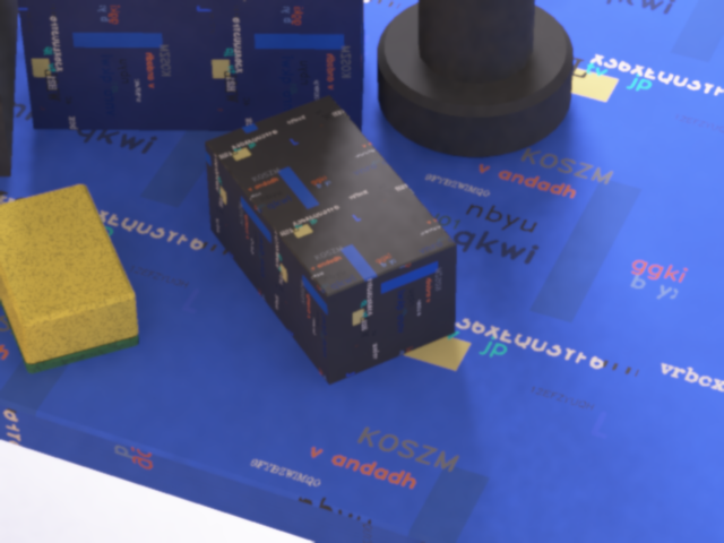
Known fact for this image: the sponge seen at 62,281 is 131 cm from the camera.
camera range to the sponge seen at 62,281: 131 cm
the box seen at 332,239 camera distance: 129 cm
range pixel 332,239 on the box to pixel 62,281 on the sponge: 13 cm
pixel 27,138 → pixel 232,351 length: 19 cm
